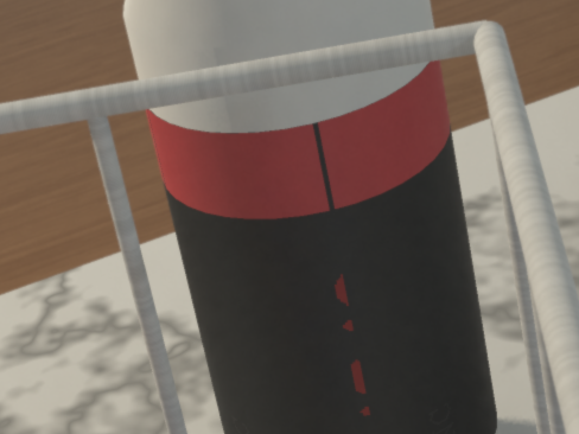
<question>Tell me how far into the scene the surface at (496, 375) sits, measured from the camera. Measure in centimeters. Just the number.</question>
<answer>39.9</answer>
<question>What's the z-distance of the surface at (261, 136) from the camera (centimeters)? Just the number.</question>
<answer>30.2</answer>
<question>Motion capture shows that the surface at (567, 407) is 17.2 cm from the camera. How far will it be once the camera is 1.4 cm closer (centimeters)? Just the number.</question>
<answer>15.8</answer>
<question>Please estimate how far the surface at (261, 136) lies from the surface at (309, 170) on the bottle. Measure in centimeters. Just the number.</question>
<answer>1</answer>
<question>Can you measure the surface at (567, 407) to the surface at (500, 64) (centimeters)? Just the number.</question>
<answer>7.7</answer>
